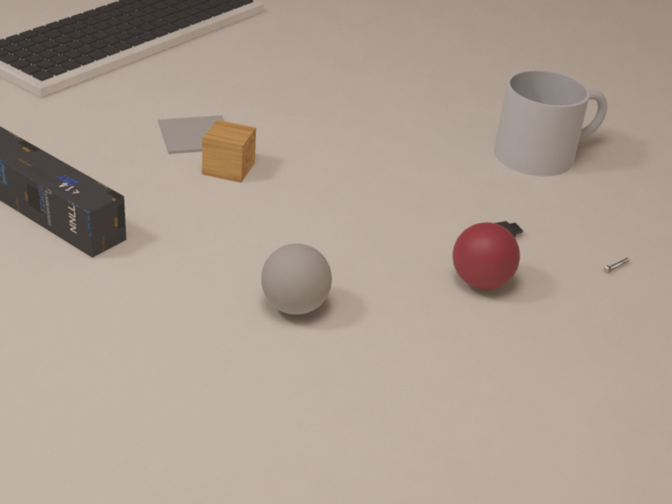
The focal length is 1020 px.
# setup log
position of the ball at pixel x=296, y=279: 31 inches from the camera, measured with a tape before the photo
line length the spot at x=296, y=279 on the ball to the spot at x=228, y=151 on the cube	9 inches
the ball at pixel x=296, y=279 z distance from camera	31 inches
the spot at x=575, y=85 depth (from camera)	41 inches
